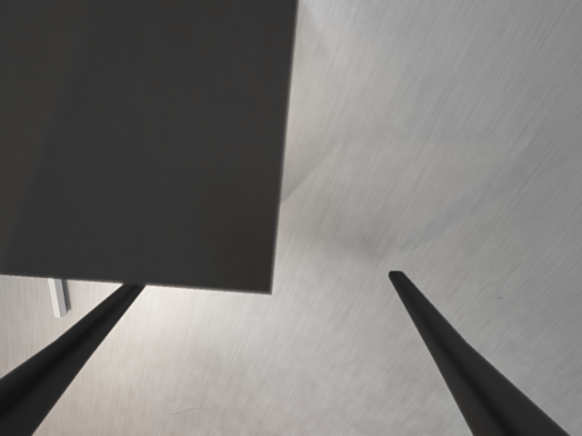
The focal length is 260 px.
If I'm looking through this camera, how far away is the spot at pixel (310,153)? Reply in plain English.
Looks like 11.1 centimetres.

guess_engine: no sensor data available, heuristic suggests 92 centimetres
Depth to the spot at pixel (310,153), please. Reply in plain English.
Roughly 11.1 centimetres from the viewpoint.

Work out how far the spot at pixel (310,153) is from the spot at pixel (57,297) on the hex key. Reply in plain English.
About 14.5 centimetres.

